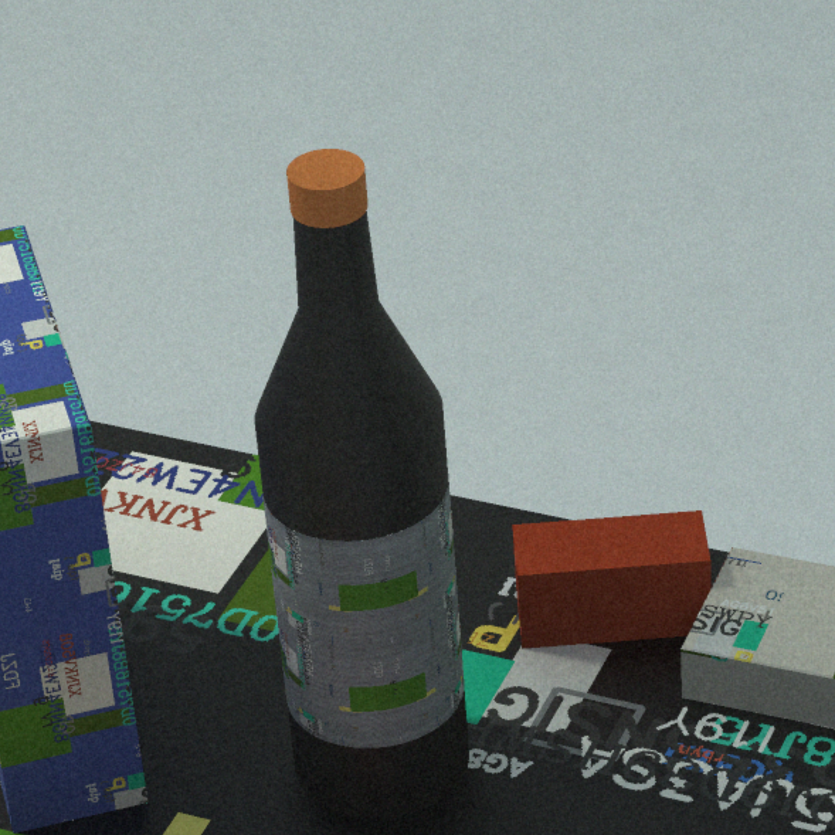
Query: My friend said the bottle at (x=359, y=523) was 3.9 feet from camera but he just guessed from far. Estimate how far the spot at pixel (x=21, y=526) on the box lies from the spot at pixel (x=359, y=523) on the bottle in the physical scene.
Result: around 0.4 feet
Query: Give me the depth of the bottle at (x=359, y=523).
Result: around 4.5 feet
